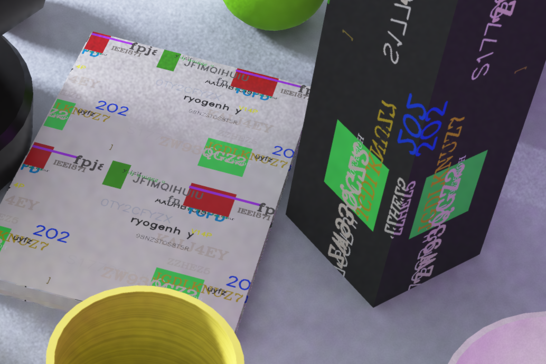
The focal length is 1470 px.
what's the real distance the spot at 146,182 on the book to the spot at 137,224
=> 30 mm
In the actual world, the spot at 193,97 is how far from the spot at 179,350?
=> 226 mm
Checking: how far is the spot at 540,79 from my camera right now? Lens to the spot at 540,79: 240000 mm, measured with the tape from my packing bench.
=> Roughly 850 mm. The 240000 mm figure must have the wrong number or unit.
